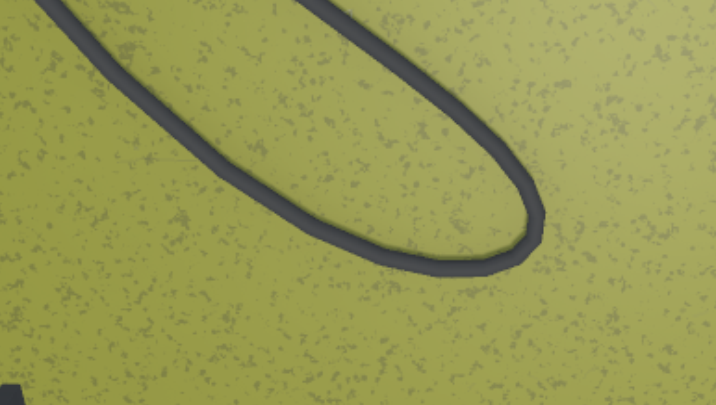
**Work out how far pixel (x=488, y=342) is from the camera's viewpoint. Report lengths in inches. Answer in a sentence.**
In camera coordinates, pixel (x=488, y=342) has a depth of 18.5 inches.

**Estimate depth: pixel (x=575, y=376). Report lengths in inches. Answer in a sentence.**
The camera sees pixel (x=575, y=376) at a depth of 18.5 inches.

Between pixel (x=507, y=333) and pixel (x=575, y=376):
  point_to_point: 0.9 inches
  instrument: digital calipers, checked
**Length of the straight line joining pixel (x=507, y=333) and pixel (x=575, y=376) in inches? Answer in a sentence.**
From pixel (x=507, y=333) to pixel (x=575, y=376) it is 0.9 inches.

